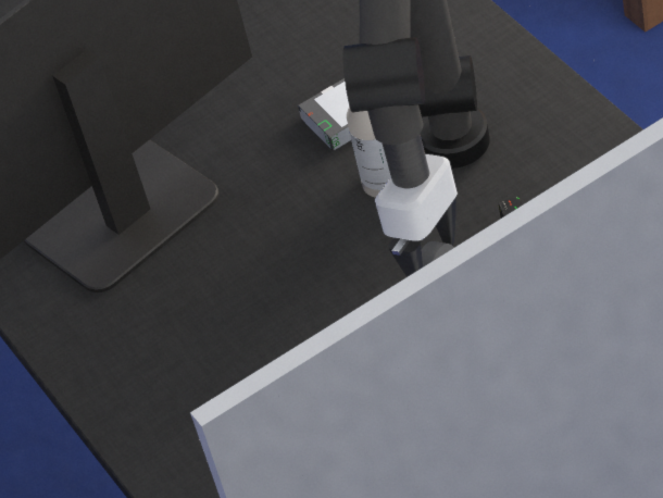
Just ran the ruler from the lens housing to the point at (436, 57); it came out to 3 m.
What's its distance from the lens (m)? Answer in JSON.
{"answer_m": 3}

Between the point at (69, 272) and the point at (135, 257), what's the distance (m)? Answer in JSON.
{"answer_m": 0.1}

